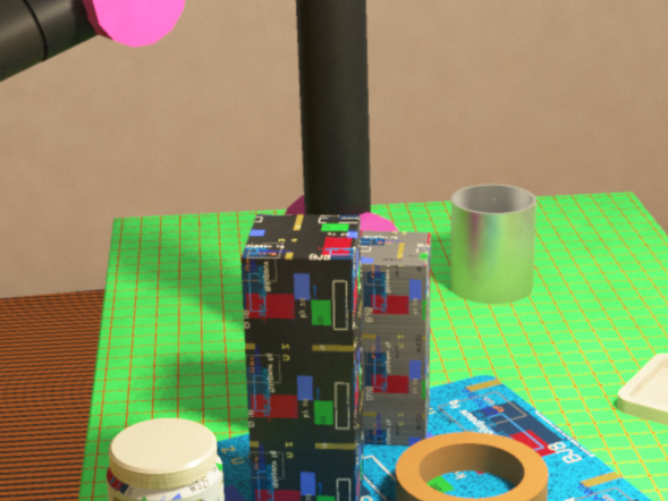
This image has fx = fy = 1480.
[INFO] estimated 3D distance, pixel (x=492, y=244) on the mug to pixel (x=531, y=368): 15 cm
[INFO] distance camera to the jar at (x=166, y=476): 92 cm
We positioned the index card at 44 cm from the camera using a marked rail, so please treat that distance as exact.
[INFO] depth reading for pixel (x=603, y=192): 358 cm
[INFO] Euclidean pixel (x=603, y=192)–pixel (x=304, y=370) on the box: 269 cm
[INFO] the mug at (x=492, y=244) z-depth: 136 cm
